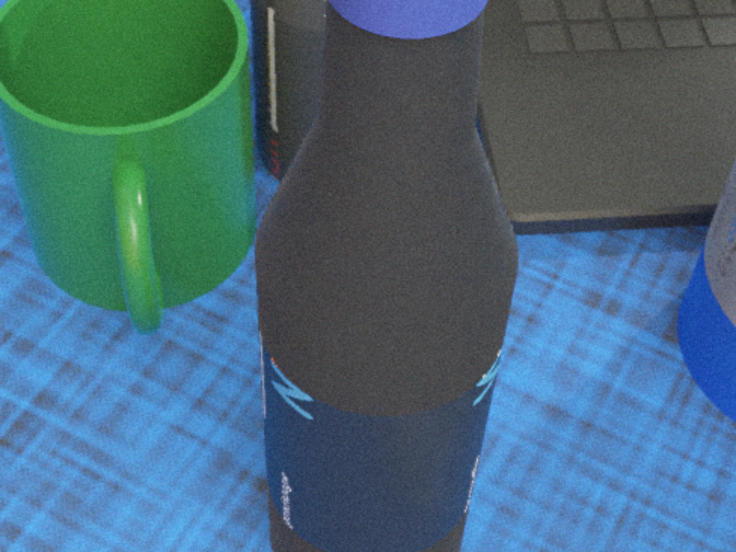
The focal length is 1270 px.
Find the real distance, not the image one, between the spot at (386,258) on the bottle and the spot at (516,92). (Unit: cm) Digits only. 26.1
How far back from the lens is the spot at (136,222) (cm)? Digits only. 37.1
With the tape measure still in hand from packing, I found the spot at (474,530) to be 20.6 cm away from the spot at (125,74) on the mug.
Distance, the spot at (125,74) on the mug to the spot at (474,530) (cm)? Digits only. 20.6
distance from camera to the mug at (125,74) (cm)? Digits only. 46.2
